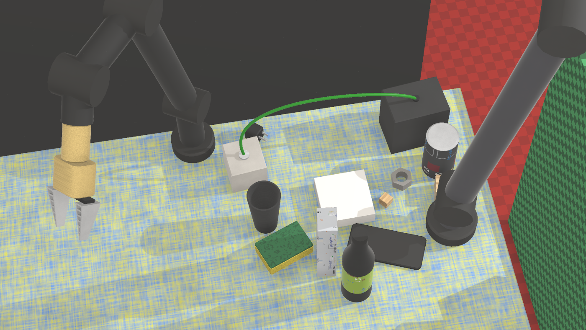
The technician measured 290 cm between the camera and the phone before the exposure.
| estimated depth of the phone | 290 cm |
